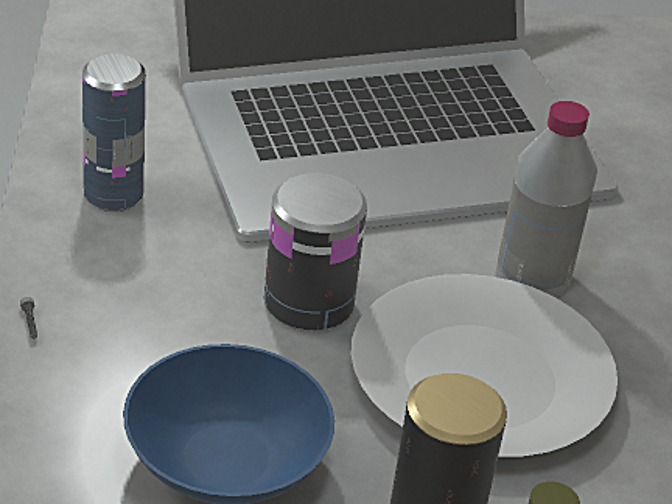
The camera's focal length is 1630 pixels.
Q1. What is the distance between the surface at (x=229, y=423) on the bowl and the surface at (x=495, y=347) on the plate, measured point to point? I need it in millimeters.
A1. 232

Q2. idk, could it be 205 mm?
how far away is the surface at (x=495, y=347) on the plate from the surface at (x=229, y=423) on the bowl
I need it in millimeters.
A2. 232

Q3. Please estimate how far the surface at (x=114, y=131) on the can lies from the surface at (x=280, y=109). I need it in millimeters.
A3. 224

